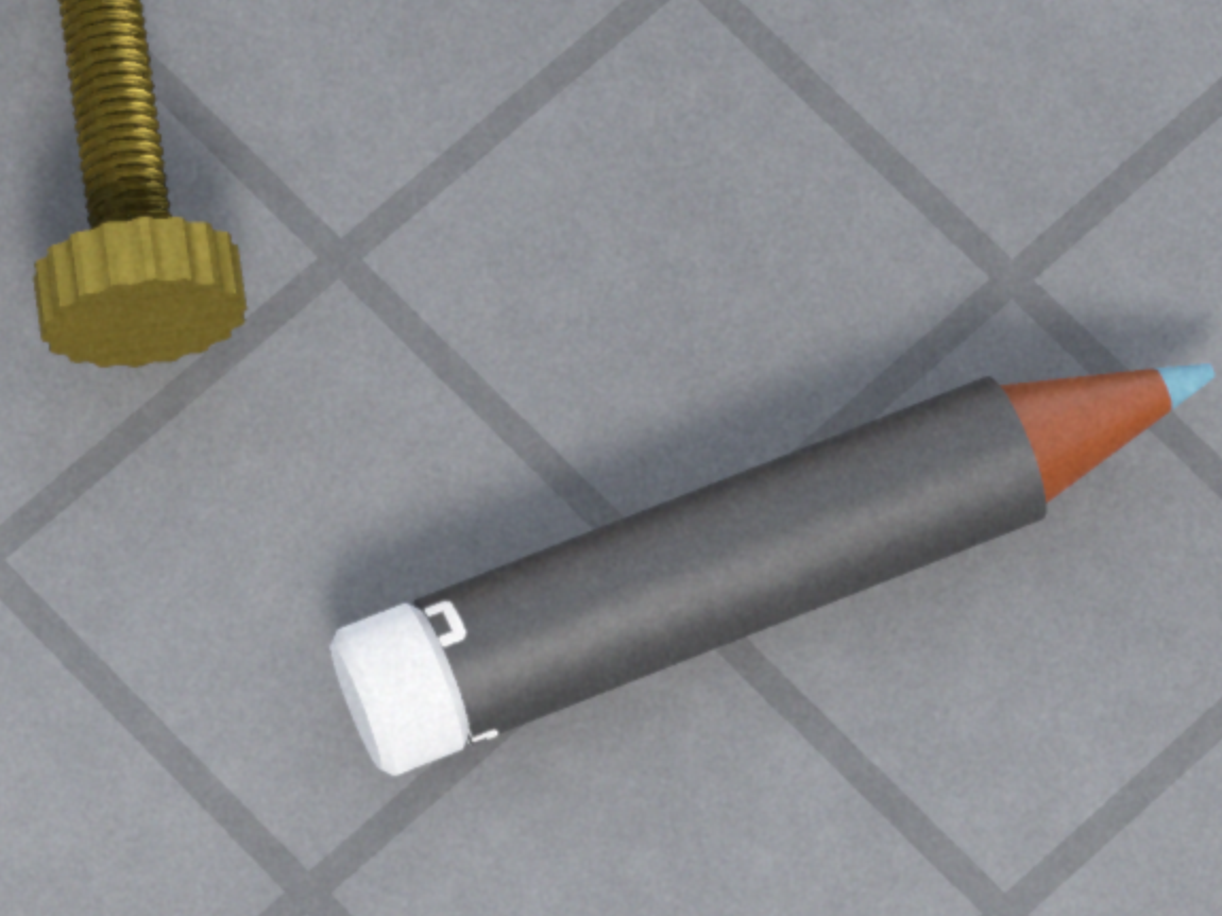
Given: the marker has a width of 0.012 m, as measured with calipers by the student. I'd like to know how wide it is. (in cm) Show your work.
Real span = 1.2 cm (as stated)
No estimate is needed, so the answer is 1.2 cm.
